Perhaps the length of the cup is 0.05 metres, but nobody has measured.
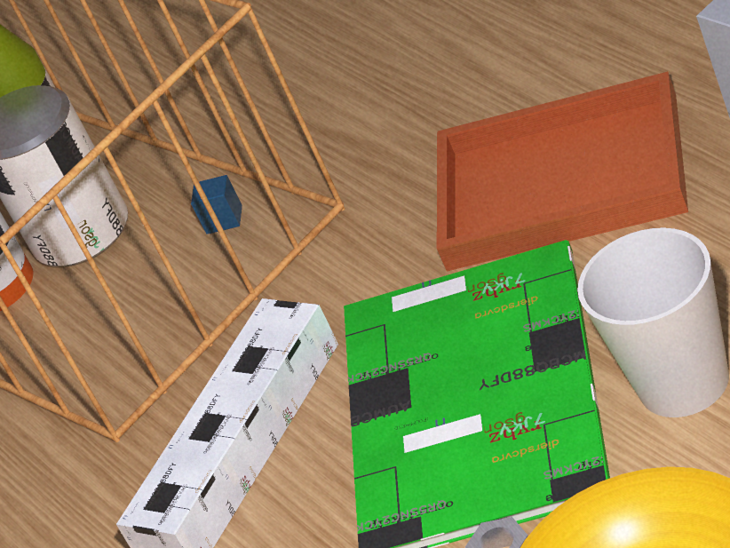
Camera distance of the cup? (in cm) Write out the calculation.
Physical size ≈ 10.9 cm
Edges: (636, 232), (667, 416)
Size in the image = √((667 − 636)² + (416 − 232)²) = 187 px
Focal length ≈ 2590 px
Distance = focal length × physical size / size in the image = 2590 × 10.9 / 187 = 151.0 cm
